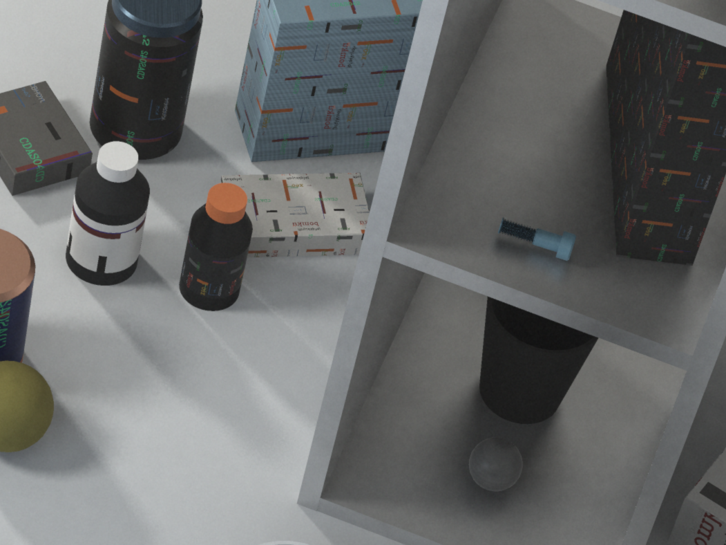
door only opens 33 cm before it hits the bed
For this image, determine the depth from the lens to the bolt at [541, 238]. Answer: About 224 cm.
